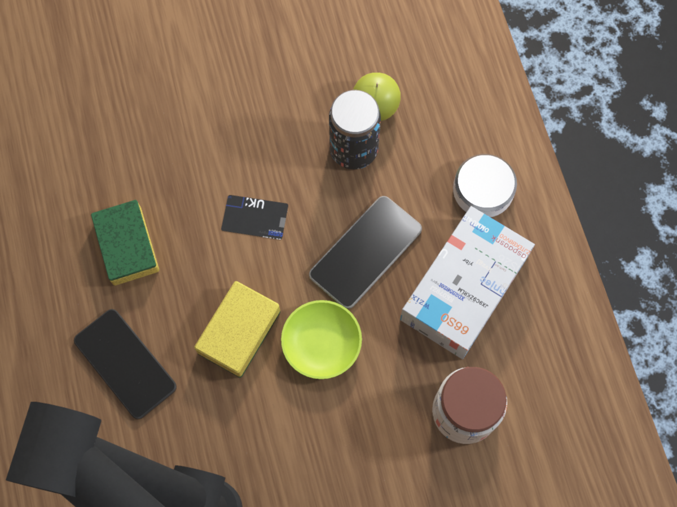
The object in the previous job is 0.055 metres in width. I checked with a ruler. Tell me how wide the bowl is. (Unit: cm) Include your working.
Depth ≈ 135.2 cm
Endpoints: (281, 339), (361, 339)
Size in pixels = 361 − 281 = 80 px
Focal length ≈ 1020 px
Actual size = depth × size in pixels ÷ focal length = 135.2 × 80 ÷ 1020 = 10.6 cm
